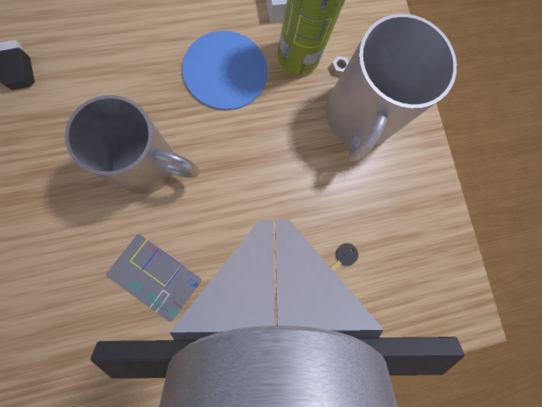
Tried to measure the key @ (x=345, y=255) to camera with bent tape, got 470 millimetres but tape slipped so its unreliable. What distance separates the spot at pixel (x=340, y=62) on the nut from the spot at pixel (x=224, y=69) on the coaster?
144 millimetres.
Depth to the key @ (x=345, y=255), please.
342 millimetres.
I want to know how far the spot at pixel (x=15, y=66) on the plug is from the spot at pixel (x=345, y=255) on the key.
413 millimetres.
